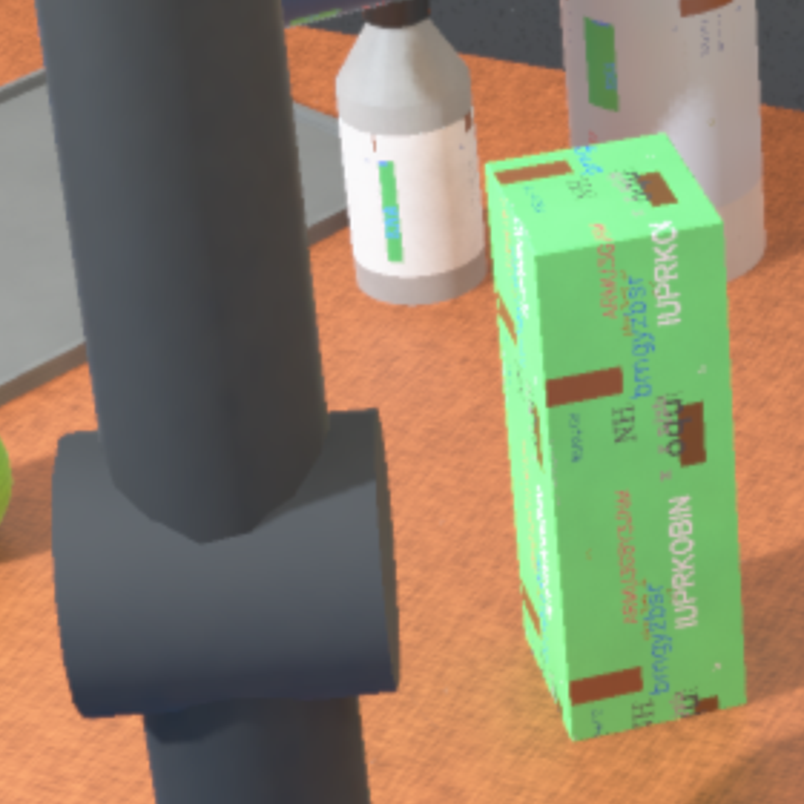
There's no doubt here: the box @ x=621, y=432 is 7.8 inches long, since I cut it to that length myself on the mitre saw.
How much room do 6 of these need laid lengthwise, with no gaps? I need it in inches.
46.8 inches

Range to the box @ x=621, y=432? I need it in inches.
42.2 inches

